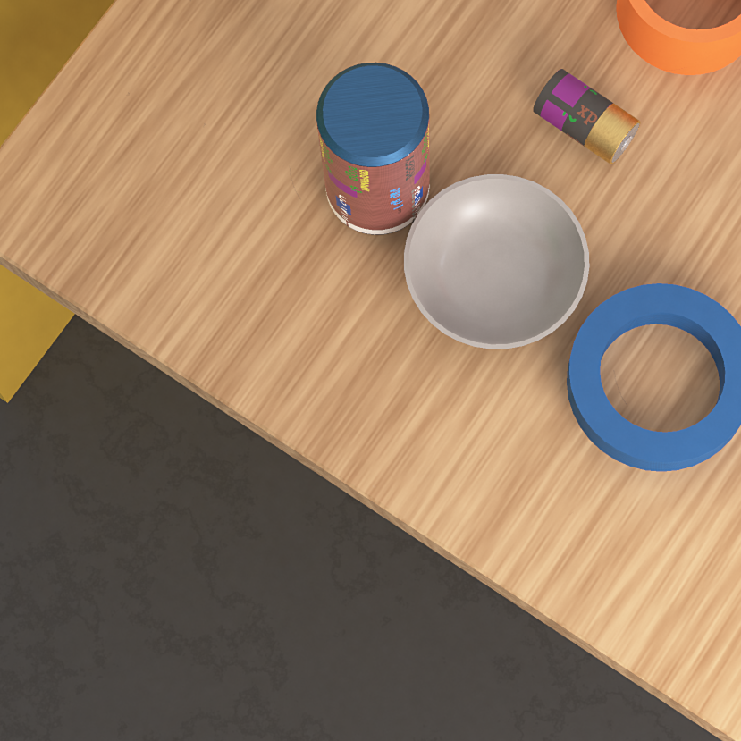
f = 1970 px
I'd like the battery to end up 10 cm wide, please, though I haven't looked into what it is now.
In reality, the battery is 3 cm wide.
